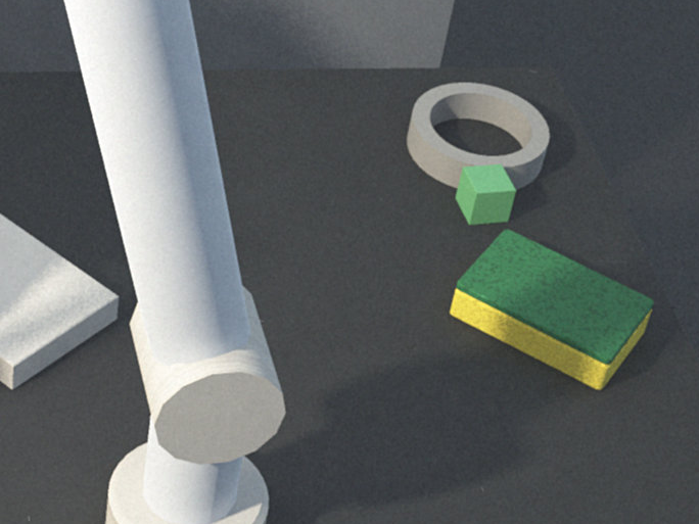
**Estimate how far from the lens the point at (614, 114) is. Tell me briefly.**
96.3 inches, roughly.

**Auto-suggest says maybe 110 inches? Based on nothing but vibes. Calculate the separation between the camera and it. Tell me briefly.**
It's roughly 96.3 inches from the lens.

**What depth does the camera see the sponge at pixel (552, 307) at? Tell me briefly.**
About 45.7 inches.

